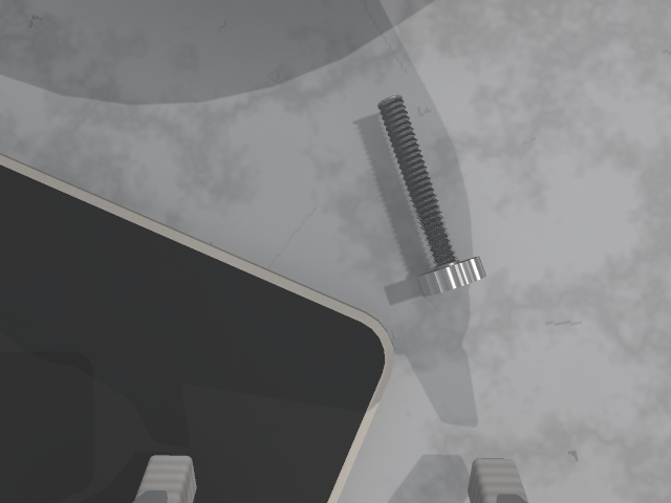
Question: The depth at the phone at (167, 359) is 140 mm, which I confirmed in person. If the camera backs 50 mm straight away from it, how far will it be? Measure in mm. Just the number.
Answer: 190

